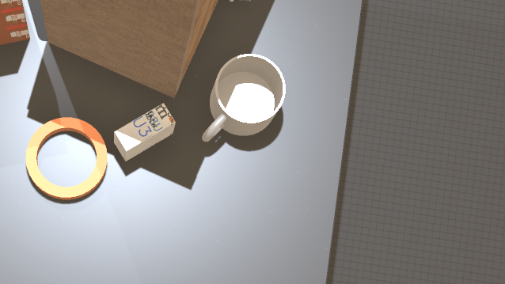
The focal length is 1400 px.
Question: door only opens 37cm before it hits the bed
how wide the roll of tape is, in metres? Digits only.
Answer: 0.1

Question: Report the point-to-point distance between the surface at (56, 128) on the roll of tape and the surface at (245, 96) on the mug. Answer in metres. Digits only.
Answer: 0.25

